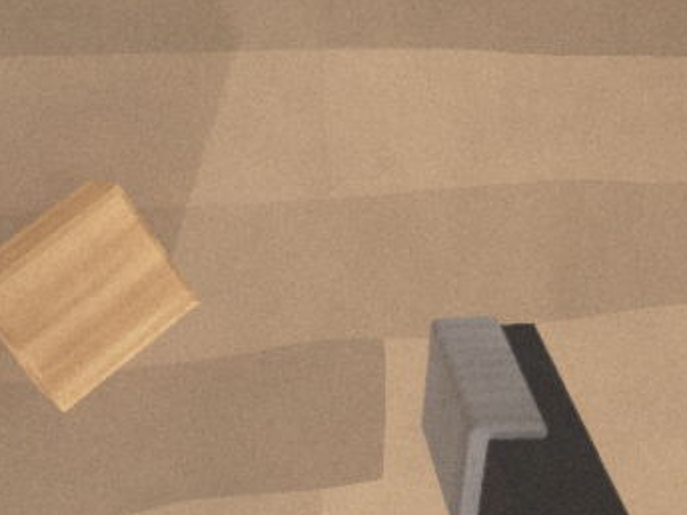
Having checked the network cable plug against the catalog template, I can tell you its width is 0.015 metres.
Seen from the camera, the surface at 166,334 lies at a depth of 0.26 metres.
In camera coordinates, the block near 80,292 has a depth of 0.22 metres.
